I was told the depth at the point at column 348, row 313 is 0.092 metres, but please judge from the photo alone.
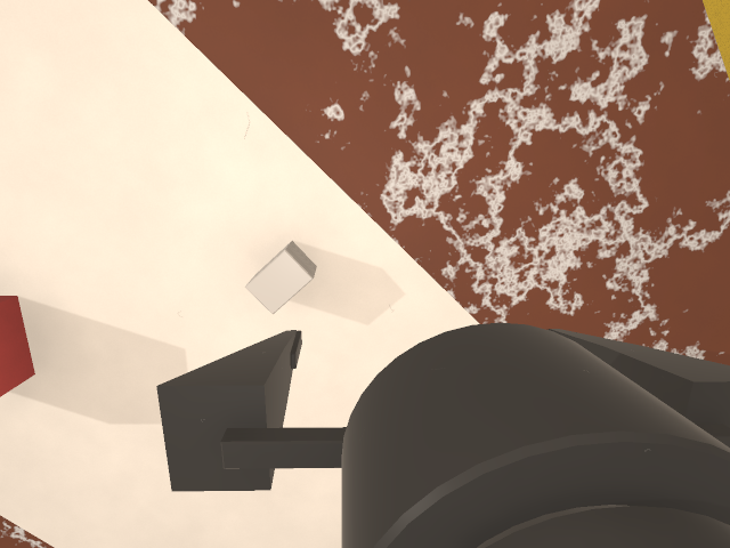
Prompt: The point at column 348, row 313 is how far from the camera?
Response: 0.221 metres

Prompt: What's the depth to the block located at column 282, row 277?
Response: 0.184 metres

